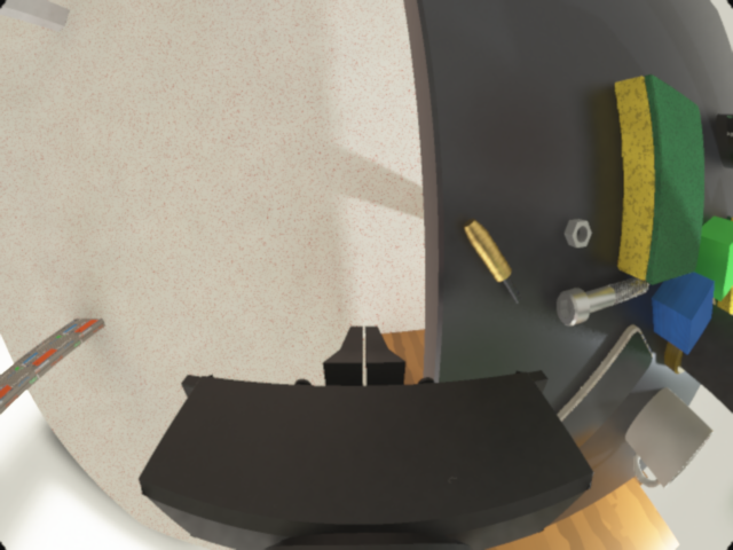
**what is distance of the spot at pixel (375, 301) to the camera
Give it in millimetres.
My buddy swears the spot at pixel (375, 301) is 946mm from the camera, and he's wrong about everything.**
1091mm

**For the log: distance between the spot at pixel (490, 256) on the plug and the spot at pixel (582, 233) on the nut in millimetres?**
61mm

